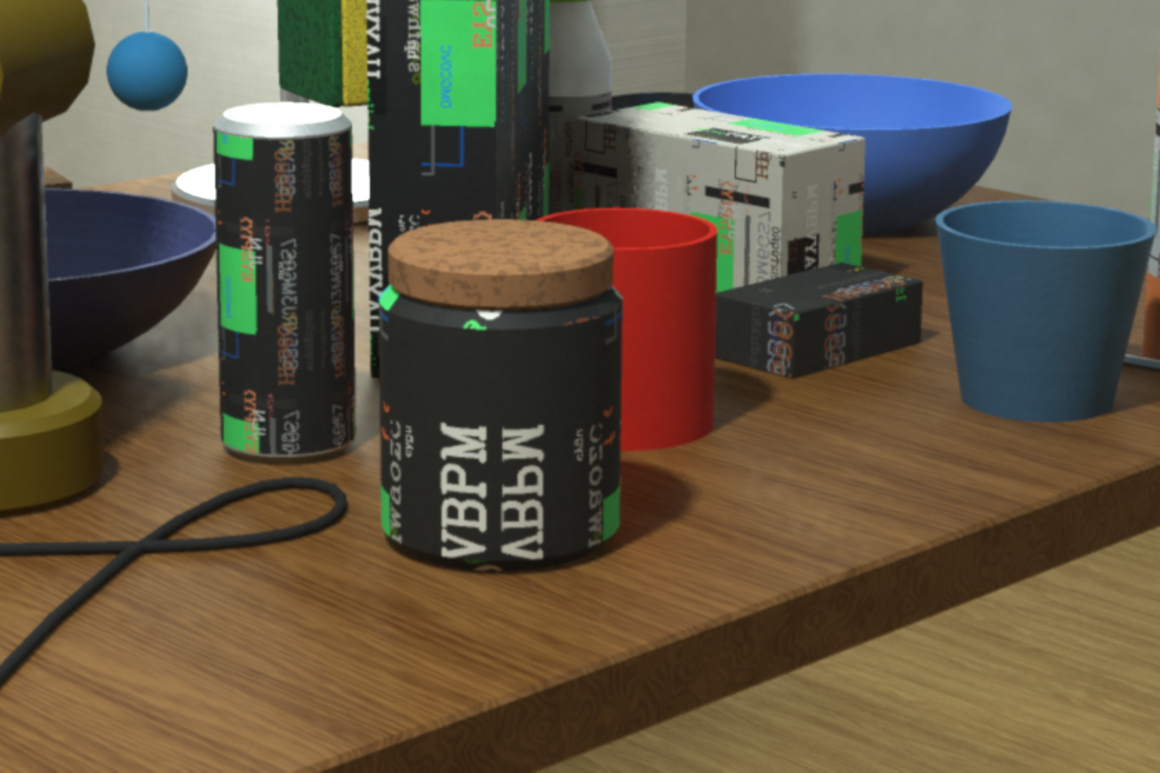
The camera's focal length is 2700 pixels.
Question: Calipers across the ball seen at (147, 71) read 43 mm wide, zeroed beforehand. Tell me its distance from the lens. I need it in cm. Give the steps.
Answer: Physical size ≈ 4.3 cm (from the question)
Edge pixels: (107, 71), (187, 71)
Apparent size = 187 − 107 = 80 px
Distance = focal length × physical size ÷ apparent size = 2700 × 4.3 ÷ 80 = 145.1 cm
